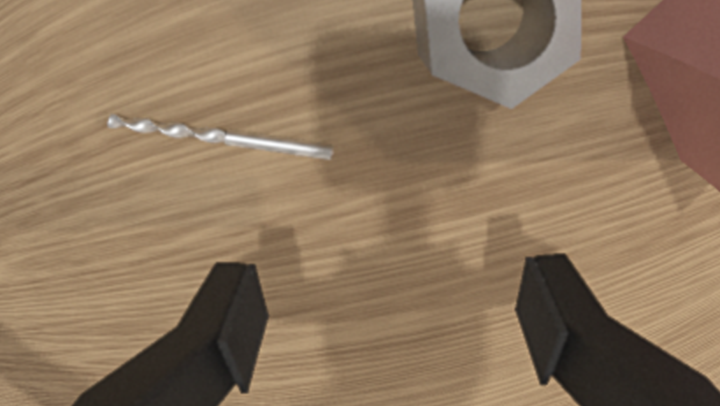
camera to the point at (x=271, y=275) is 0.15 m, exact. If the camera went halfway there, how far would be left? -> That comes to 0.075 m.
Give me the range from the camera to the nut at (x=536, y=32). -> Depth: 0.094 m.
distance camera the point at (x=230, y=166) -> The depth is 0.125 m.
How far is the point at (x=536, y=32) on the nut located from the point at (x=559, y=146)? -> I get 0.045 m.
